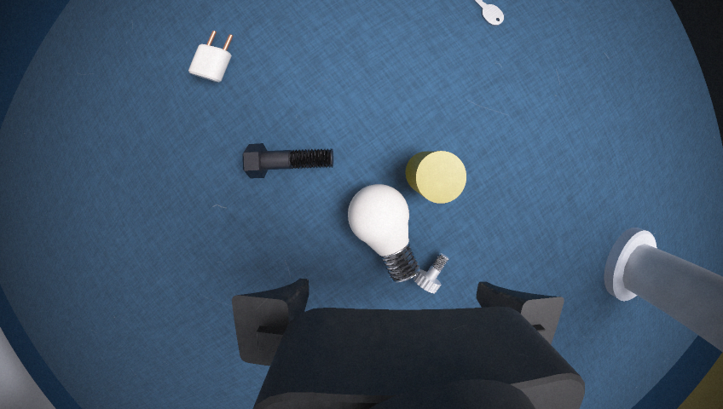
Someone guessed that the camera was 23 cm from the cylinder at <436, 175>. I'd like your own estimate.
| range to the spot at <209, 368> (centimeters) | 29 |
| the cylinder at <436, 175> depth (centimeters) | 20 |
